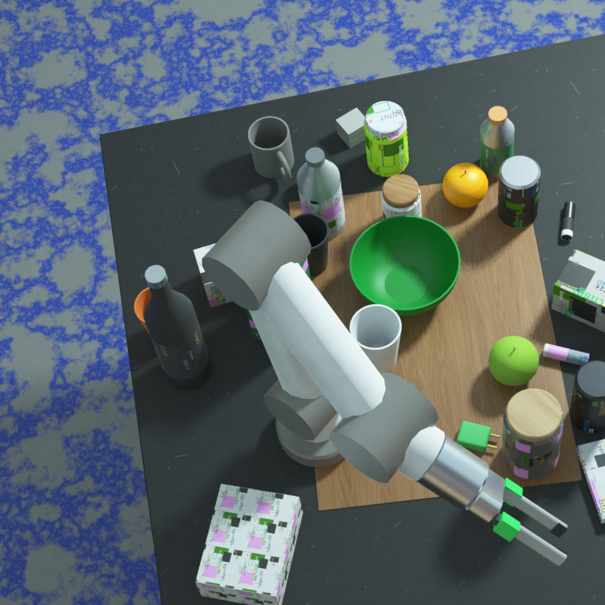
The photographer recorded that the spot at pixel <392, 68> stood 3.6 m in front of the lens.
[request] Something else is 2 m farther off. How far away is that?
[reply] 5.6 m
